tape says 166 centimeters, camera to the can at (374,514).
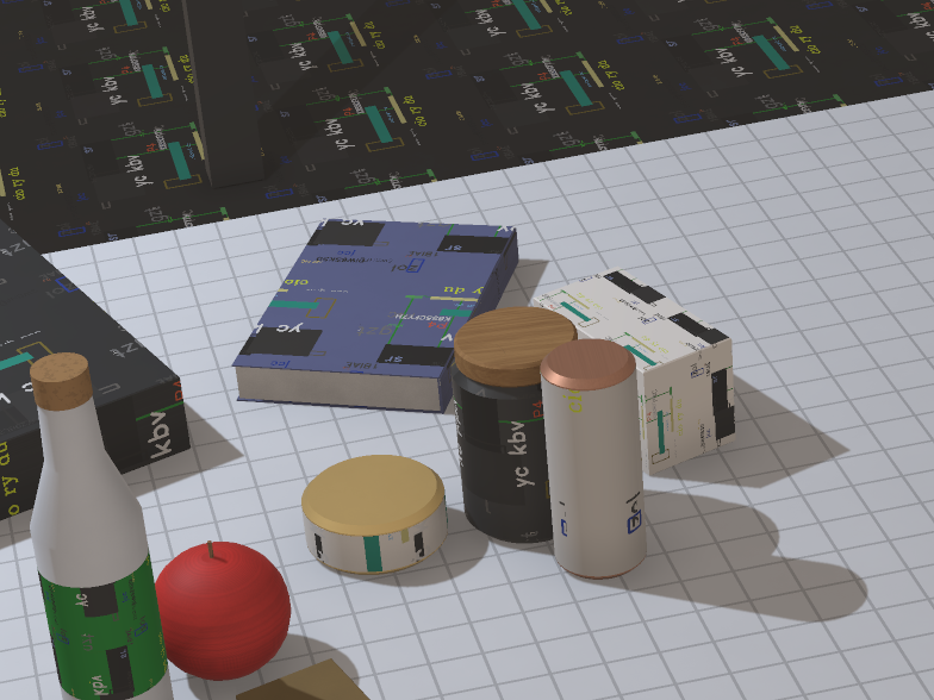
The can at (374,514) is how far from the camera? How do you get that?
Distance from the camera ≈ 166.0 cm, as given
No estimate is needed, so the answer is 166.0 cm.
